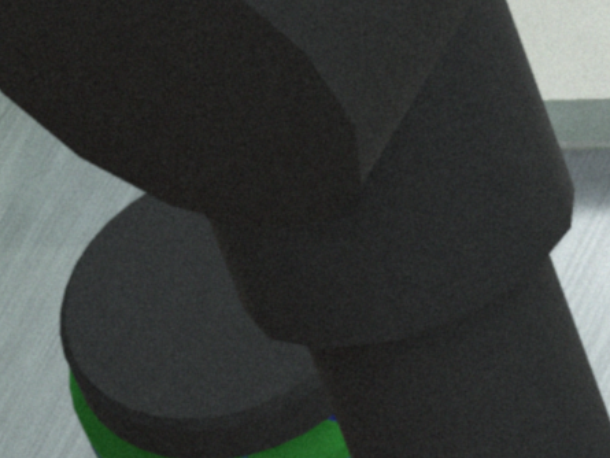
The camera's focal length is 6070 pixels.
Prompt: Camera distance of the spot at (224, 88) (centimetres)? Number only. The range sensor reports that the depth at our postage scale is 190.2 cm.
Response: 93.7

